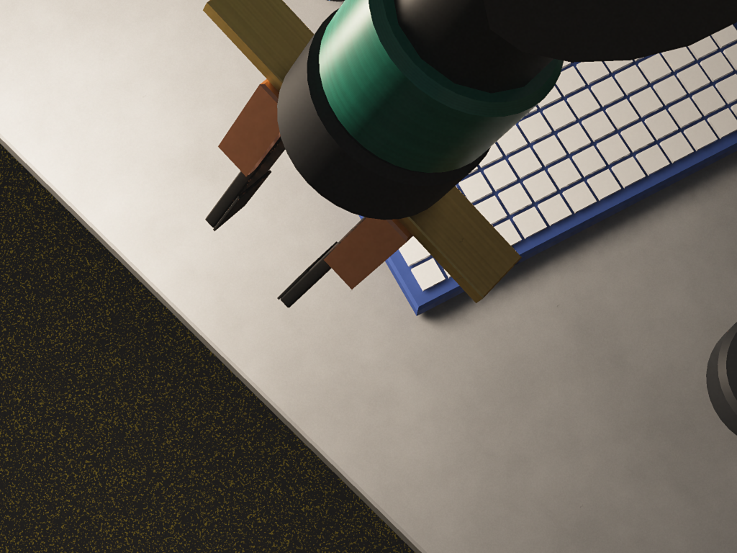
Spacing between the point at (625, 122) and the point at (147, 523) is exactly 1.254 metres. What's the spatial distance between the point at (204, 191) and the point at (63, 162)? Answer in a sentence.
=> A string stretched from the point at (204, 191) to the point at (63, 162) would measure 0.119 metres.
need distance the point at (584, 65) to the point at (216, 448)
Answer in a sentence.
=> A straight line from the point at (584, 65) to the point at (216, 448) would be 1.193 metres long.
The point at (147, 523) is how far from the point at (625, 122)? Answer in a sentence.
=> Measured in 3D, the distance from the point at (625, 122) to the point at (147, 523) is 1.254 metres.
